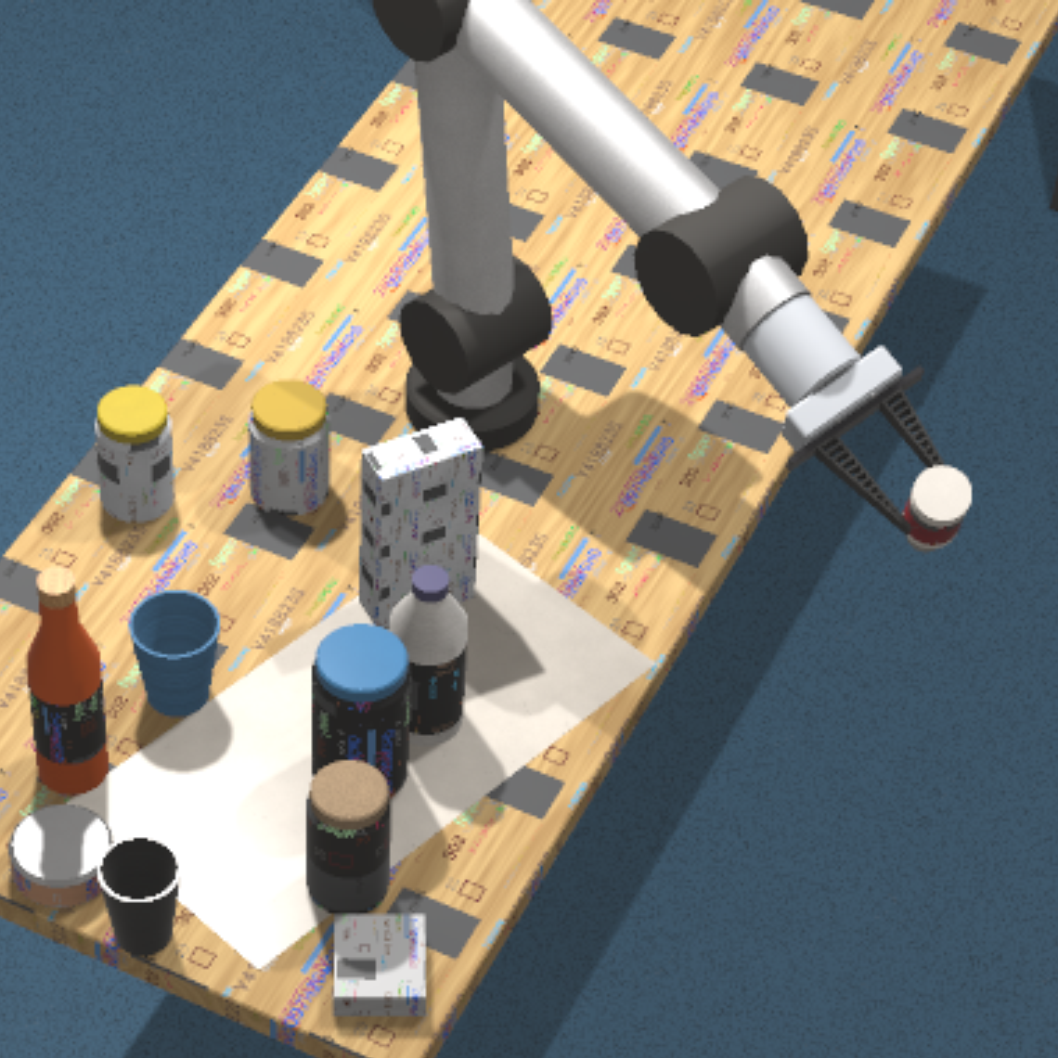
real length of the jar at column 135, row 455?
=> roughly 0.12 m
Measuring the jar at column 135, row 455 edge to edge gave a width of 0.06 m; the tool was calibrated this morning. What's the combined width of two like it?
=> 0.12 m
